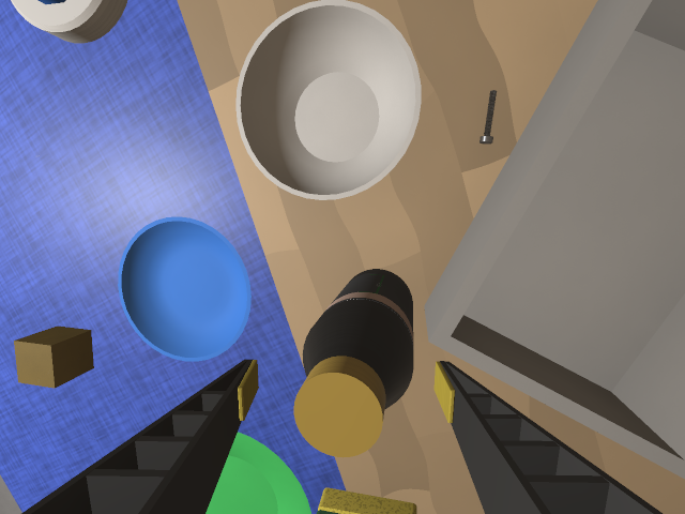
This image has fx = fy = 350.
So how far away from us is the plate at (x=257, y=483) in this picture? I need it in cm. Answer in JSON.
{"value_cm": 28.6}
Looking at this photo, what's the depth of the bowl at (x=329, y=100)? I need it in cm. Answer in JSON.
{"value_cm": 23.2}
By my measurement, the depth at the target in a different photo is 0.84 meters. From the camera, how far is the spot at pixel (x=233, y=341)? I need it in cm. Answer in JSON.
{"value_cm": 25.3}
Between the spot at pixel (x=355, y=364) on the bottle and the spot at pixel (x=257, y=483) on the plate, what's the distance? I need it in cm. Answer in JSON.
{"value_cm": 23.1}
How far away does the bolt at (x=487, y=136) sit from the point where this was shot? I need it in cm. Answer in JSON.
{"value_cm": 21.4}
